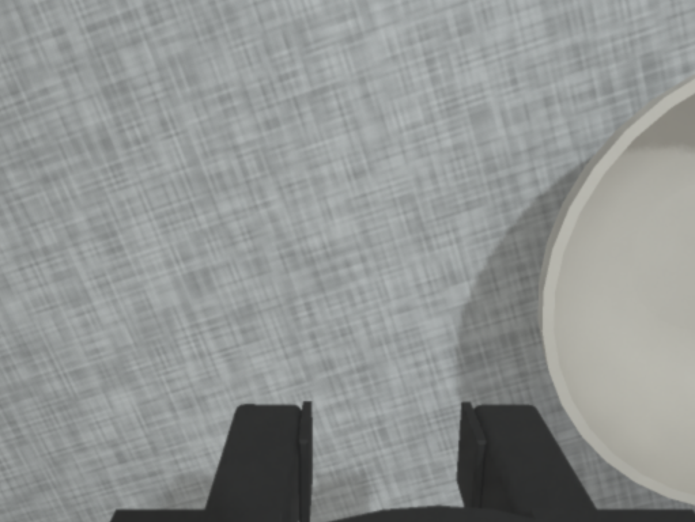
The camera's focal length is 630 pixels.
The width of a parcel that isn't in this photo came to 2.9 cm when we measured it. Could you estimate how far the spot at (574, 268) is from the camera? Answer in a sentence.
The spot at (574, 268) has a depth from the camera of 19.2 cm.

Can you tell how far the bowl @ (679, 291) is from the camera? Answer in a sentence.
The distance from the camera to the bowl @ (679, 291) is 20.3 cm.

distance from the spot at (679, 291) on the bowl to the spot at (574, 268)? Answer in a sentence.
The straight-line distance between the spot at (679, 291) on the bowl and the spot at (574, 268) is 4 cm.

